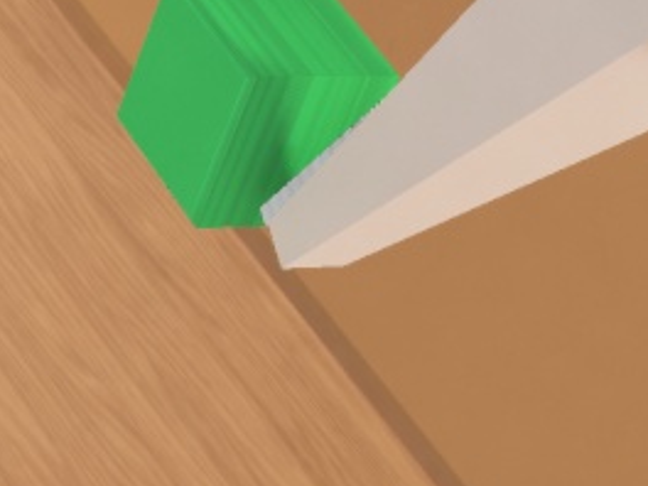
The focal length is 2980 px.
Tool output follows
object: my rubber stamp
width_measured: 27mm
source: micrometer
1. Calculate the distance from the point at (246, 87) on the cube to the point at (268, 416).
1143mm
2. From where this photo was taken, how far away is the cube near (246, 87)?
345mm
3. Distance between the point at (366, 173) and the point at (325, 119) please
23mm
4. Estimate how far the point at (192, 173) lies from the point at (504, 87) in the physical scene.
59mm
